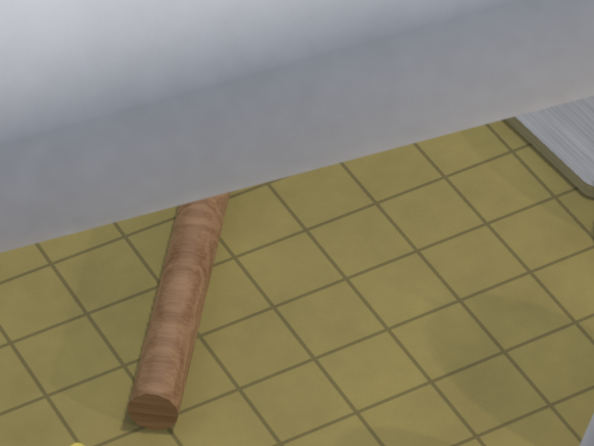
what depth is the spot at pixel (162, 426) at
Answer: 133.6 centimetres.
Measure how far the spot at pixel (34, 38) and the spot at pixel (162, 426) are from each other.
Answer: 54.9 centimetres.
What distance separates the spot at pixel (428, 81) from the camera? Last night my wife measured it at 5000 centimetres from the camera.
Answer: Roughly 77.4 centimetres. The 5000 centimetres figure must have the wrong number or unit.
